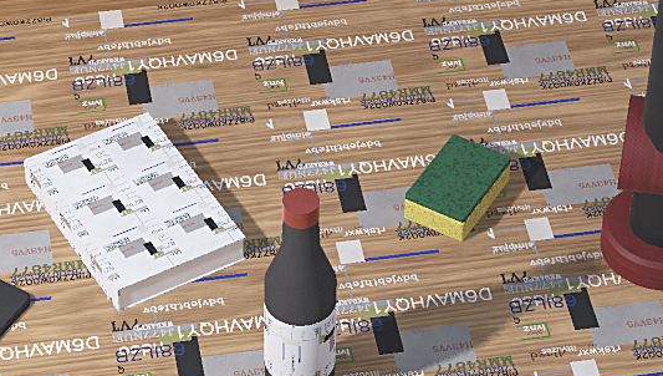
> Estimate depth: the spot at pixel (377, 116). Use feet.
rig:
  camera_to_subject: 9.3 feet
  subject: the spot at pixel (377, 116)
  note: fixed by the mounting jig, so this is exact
Seen from the camera, the spot at pixel (377, 116) lies at a depth of 9.3 feet.
